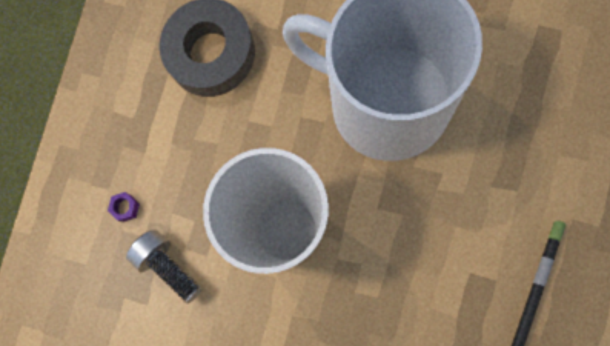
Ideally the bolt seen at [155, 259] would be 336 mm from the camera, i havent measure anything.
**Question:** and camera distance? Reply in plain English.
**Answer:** Estimated at 367 mm.

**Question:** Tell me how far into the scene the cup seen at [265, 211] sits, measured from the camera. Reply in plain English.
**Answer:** Estimated at 386 mm.

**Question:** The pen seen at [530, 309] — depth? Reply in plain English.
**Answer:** 352 mm.

